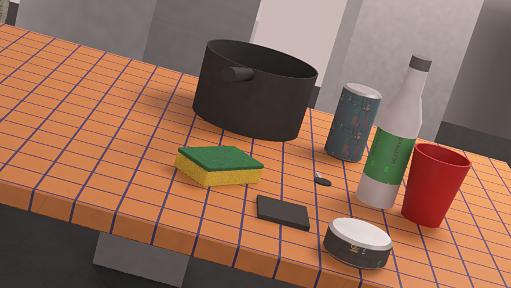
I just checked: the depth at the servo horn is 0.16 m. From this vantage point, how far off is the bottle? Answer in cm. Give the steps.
True size ~ 5.8 cm
Opposite edges: (378, 124), (416, 137)
Apparent size = sqrt((416 - 378)**2 + (137 - 124)**2) = 40 px
Focal length ~ 950 px
Depth = focal length * true size / apparent size = 950 * 5.8 / 40 = 137.8 cm
